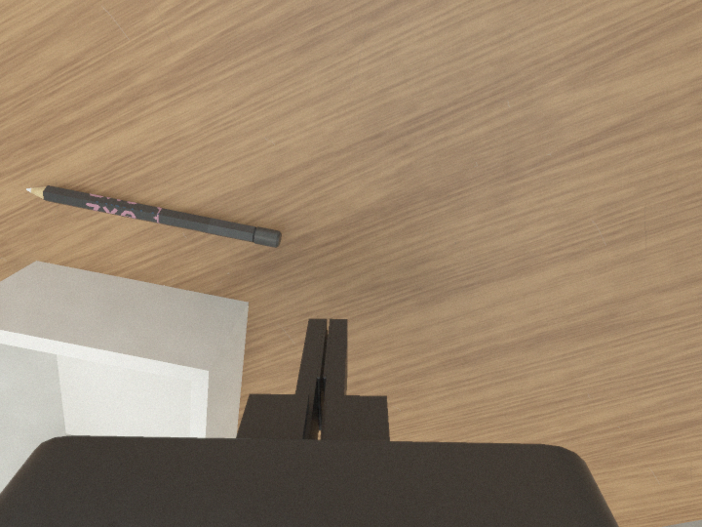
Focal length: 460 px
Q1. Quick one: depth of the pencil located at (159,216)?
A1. ~8.5 in.

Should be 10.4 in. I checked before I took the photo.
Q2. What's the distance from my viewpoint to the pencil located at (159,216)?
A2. 10.4 in.

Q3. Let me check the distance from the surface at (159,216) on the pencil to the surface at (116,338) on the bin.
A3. ~2.8 in.

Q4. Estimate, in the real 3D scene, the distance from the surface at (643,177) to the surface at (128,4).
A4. ~10.9 in.

